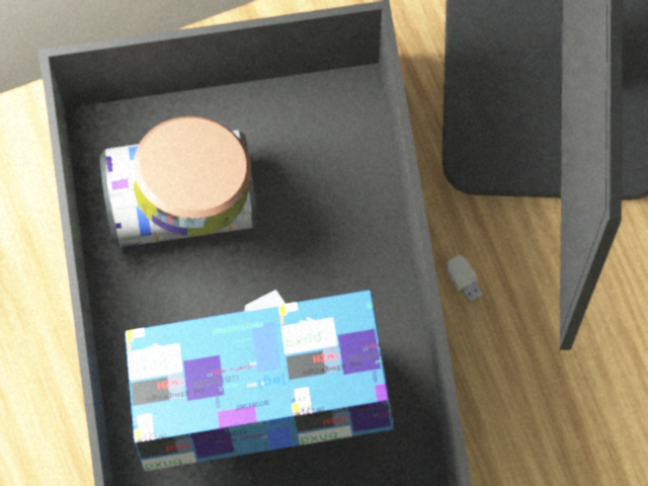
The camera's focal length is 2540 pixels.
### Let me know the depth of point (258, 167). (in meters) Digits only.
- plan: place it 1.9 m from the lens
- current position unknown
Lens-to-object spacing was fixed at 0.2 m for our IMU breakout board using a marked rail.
2

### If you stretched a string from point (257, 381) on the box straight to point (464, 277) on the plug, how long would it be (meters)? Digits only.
0.2

